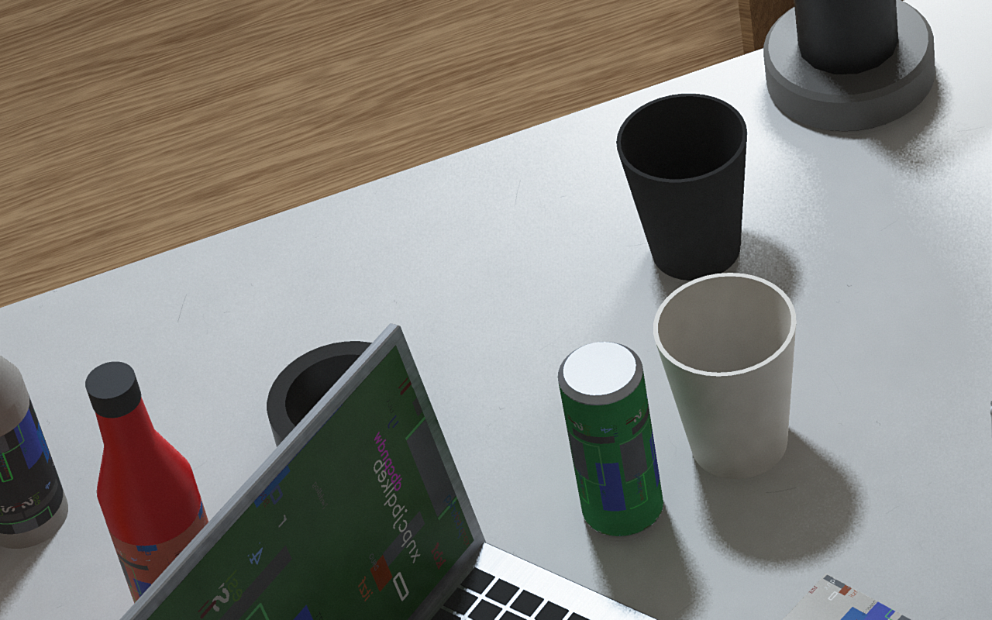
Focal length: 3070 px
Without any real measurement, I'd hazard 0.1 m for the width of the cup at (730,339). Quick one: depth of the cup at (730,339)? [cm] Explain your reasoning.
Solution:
Physical size ≈ 7.9 cm
Edges: (666, 375), (791, 375)
Size in pixels = 791 - 666 = 125 px
Depth = focal length * physical size / size in pixels = 3070 * 7.9 / 125 = 194.0 cm
